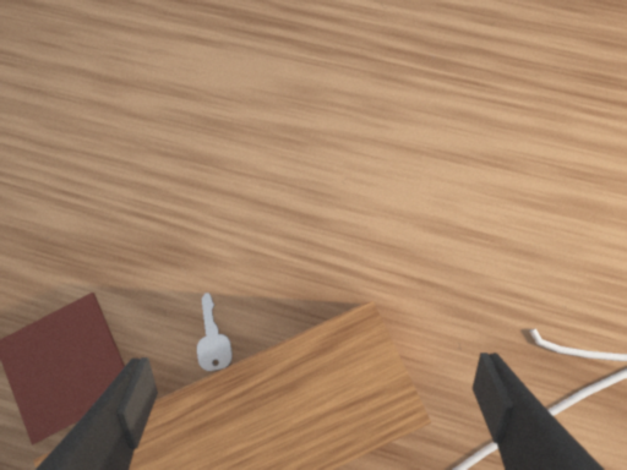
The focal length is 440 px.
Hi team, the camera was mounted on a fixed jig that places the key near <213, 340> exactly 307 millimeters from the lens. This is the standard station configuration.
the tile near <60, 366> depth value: 310 millimeters
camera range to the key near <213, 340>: 307 millimeters
